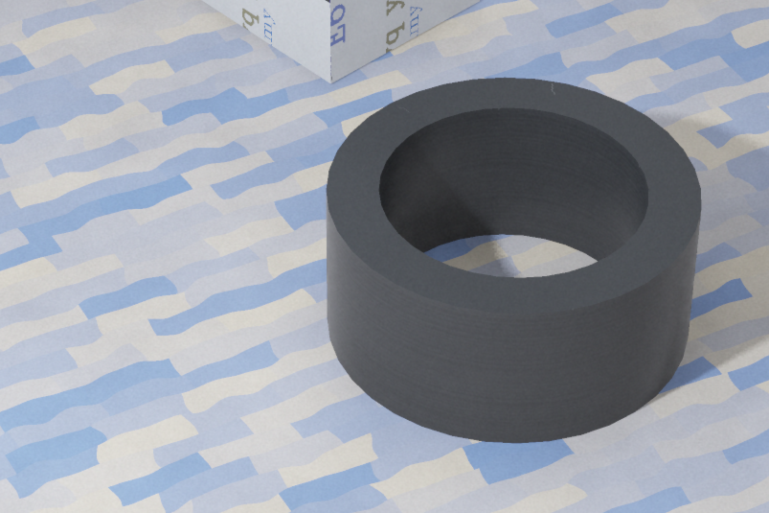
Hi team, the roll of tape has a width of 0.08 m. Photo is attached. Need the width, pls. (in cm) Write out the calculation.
True size = 8.0 cm (as stated)
So the width is 8.0 cm.
